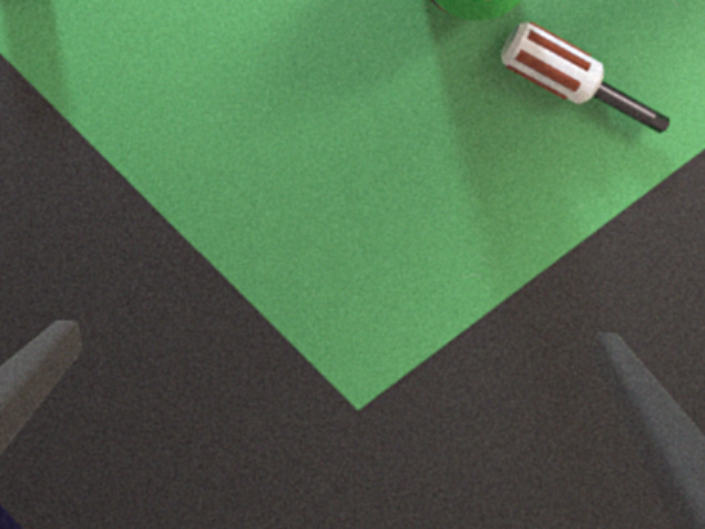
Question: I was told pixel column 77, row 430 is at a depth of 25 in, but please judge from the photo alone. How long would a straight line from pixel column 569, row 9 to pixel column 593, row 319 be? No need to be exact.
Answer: ~7 in.

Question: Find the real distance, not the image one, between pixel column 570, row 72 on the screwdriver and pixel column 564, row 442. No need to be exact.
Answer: ~10 in.

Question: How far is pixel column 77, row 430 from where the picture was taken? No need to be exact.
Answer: ~19 in.

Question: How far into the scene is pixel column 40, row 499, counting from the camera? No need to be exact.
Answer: ~20 in.

